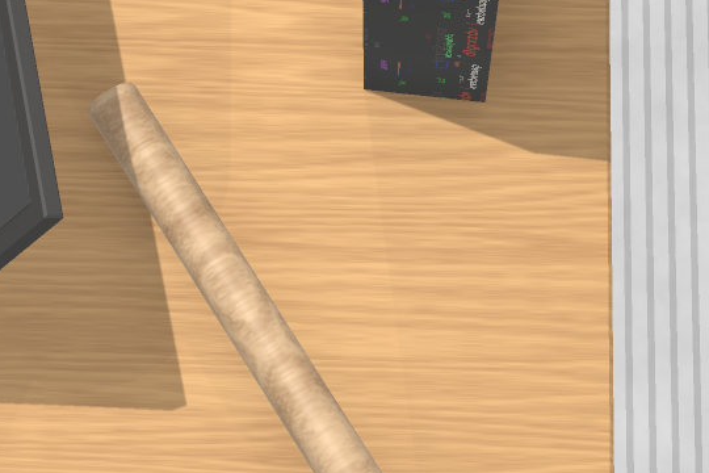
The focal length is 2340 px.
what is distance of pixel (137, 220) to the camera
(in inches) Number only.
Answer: 42
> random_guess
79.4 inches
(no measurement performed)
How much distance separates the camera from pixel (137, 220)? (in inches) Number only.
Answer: 42
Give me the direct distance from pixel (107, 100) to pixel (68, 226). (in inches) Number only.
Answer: 2.4
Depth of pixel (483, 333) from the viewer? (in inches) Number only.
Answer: 41.4
